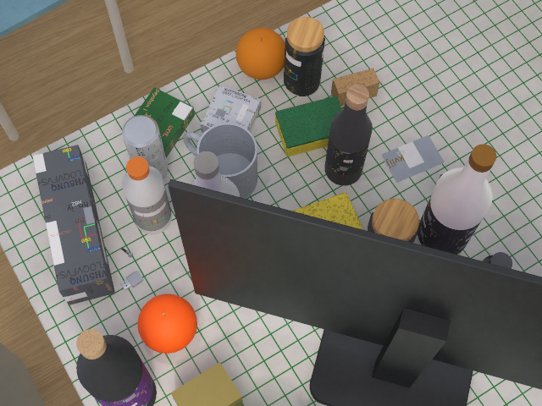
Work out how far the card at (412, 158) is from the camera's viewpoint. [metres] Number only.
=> 1.369
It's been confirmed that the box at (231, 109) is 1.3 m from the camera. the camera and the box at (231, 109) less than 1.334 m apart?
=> Yes
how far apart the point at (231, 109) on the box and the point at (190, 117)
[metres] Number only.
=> 0.065
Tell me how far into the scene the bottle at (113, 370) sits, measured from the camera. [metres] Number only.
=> 0.955
